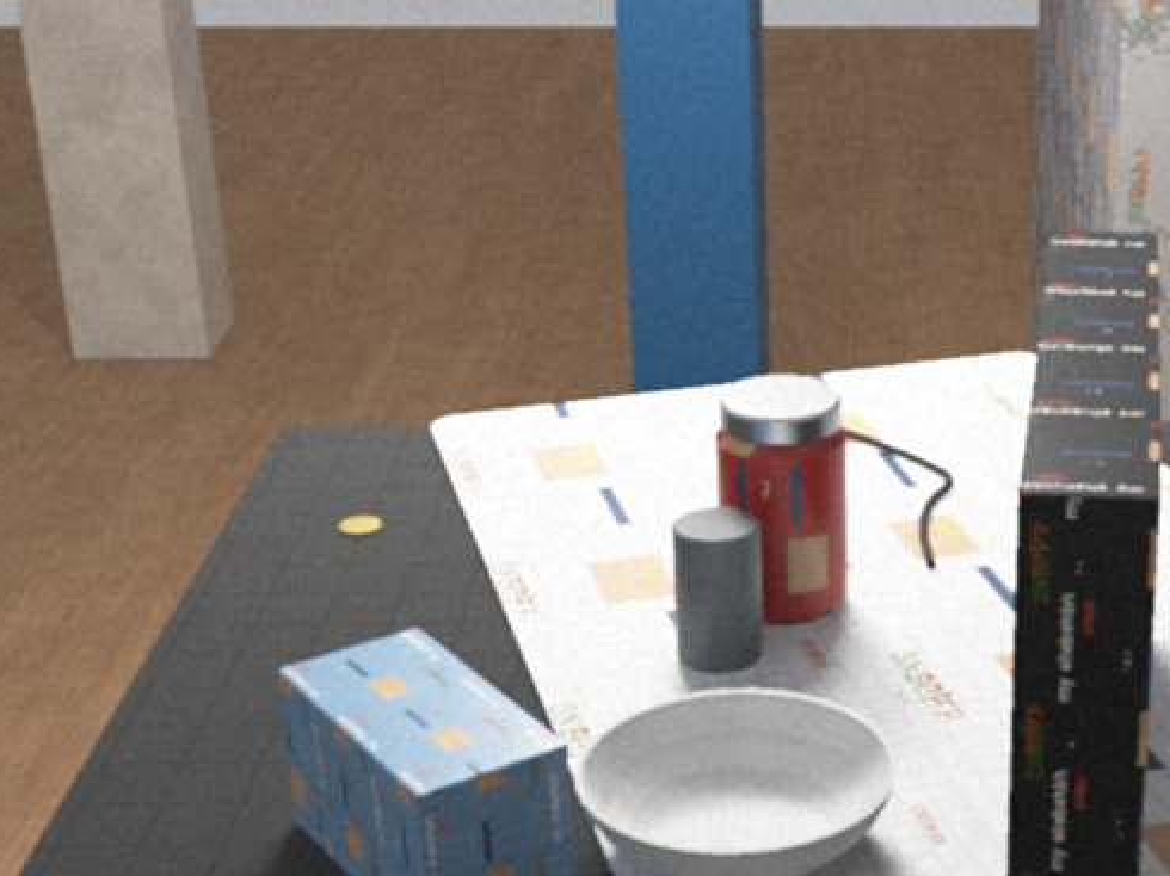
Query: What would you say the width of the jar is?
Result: 6.3 centimeters
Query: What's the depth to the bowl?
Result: 96.6 centimeters
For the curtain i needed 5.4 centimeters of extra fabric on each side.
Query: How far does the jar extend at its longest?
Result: 12.1 centimeters
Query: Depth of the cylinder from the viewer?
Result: 104.8 centimeters
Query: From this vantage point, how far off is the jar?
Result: 107.8 centimeters
